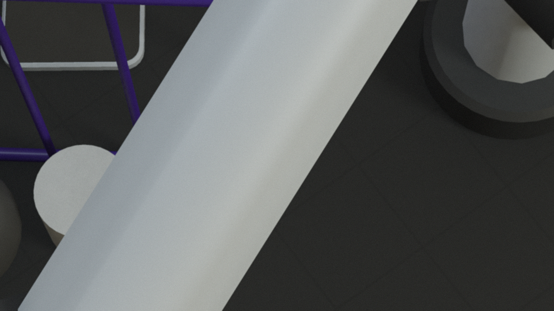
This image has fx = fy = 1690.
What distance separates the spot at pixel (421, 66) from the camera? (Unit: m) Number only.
0.88
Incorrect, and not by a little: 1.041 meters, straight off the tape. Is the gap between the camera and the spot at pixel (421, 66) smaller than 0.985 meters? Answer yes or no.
no
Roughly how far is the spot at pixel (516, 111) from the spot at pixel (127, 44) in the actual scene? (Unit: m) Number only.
0.243
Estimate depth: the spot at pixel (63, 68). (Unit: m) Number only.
1.048
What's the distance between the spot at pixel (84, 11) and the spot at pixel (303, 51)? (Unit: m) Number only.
0.472
